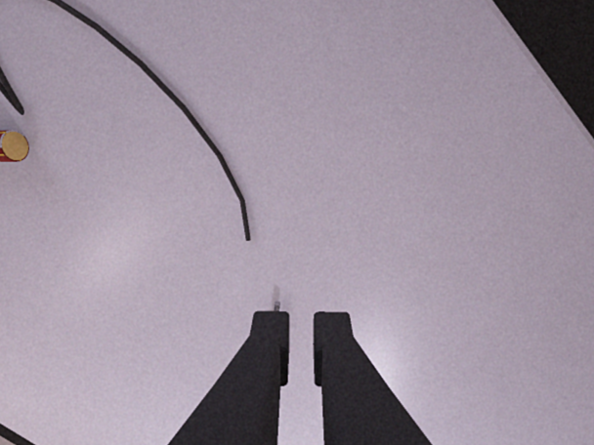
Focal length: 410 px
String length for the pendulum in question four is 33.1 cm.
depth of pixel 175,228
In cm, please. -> 25.8
